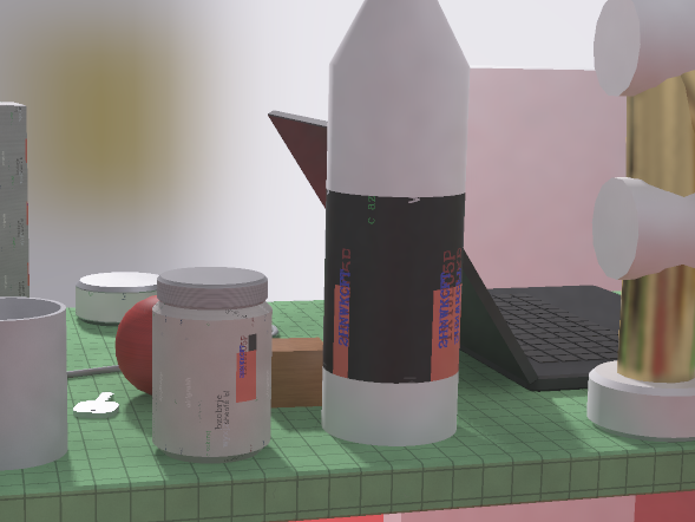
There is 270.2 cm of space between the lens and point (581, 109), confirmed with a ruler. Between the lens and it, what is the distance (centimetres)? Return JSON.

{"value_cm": 270.2}

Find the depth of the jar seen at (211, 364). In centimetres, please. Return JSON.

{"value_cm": 68.2}

